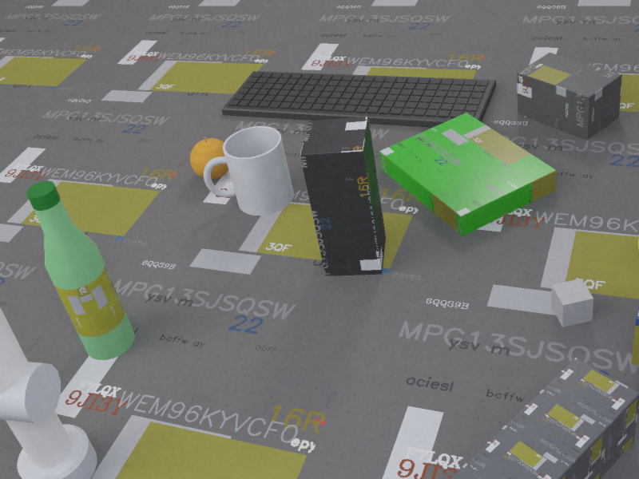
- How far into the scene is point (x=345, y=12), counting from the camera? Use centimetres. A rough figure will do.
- ~164 centimetres
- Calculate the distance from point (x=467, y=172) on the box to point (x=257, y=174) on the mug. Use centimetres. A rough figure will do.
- ~28 centimetres
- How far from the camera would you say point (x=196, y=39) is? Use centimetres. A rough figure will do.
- ~166 centimetres
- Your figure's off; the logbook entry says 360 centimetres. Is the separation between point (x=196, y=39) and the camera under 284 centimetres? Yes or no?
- No
